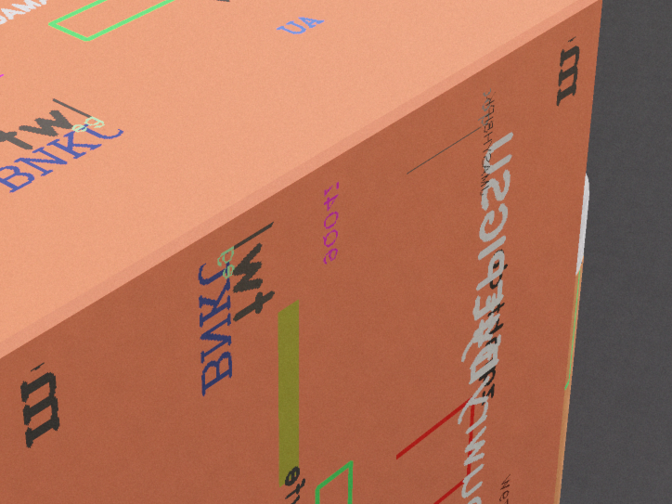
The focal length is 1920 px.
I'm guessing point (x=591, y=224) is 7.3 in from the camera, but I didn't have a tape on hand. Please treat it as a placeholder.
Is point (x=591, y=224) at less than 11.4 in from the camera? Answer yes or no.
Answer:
no
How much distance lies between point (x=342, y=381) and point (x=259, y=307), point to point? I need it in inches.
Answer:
Approximately 0.8 in.
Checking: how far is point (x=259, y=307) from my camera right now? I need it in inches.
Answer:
Roughly 7.2 in.
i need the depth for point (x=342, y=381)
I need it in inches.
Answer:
7.8 in from the camera.
